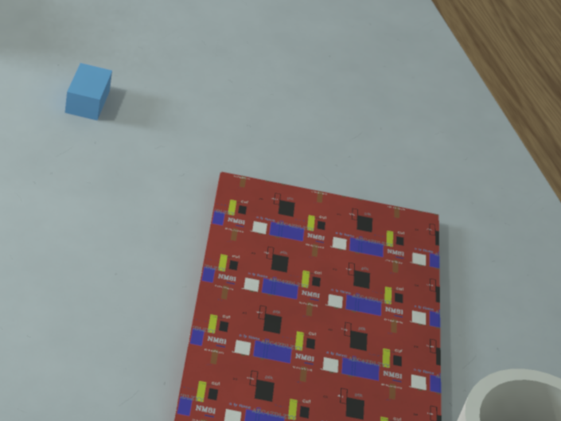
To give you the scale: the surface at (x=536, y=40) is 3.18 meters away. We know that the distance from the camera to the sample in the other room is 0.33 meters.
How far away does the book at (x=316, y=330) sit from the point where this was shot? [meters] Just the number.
1.13
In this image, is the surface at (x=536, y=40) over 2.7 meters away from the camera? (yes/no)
Yes
